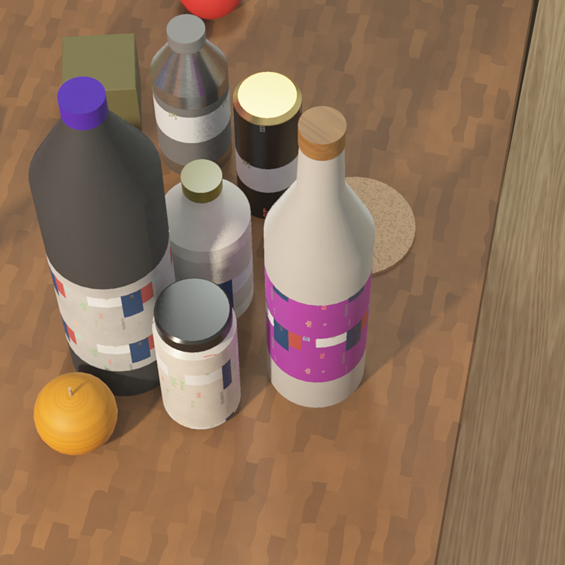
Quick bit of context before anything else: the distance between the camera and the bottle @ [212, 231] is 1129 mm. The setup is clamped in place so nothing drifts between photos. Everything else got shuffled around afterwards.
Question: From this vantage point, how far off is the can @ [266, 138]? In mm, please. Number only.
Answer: 1182

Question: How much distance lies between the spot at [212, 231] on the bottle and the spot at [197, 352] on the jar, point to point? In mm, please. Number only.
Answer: 100

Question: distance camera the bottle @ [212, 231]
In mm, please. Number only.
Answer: 1129

